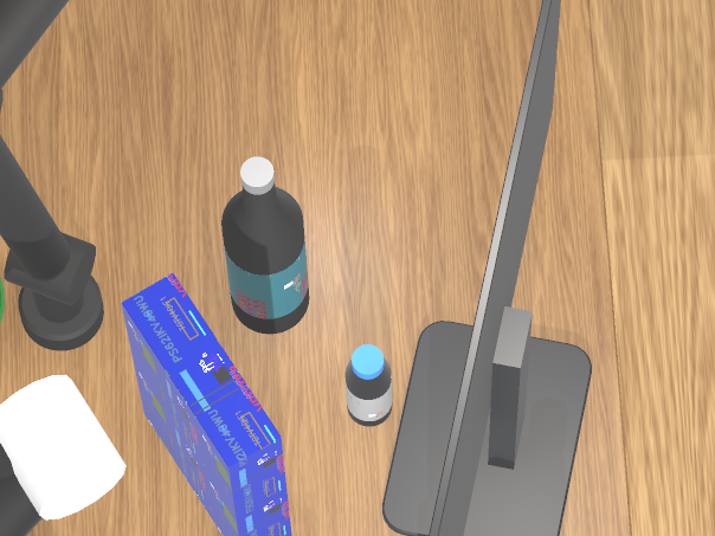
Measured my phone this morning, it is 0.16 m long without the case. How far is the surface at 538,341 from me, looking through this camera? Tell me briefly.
The depth of the surface at 538,341 is 3.53 m.
